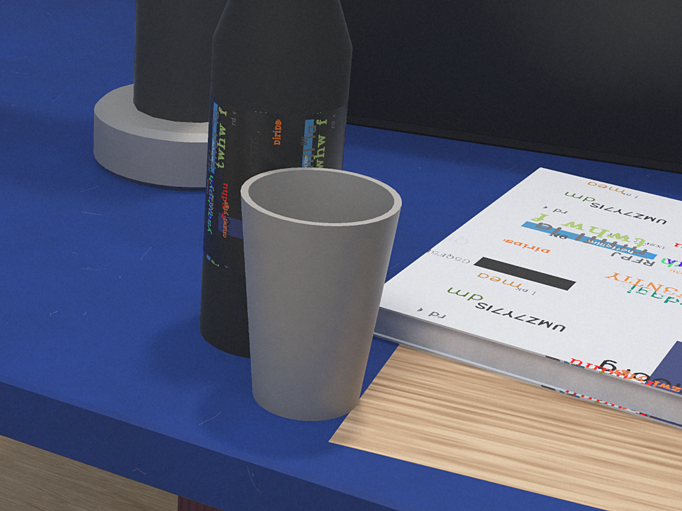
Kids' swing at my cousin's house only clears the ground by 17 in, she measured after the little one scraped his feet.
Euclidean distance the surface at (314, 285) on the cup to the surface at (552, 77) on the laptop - 15 in
